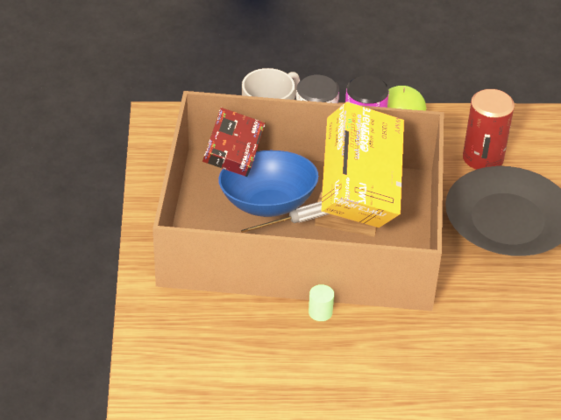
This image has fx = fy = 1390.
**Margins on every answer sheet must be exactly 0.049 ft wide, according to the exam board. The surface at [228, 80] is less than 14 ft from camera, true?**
Yes

